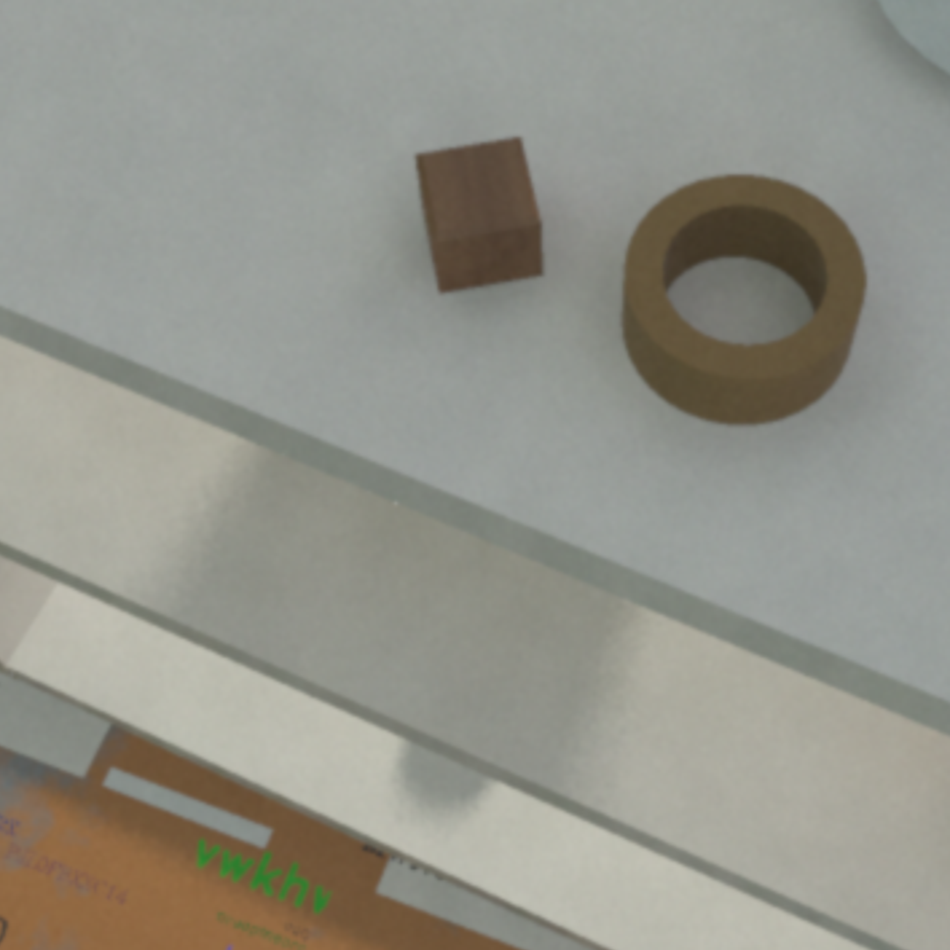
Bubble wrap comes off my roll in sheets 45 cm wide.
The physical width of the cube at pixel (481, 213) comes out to 2.2 cm.
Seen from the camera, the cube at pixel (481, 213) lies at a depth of 34.4 cm.
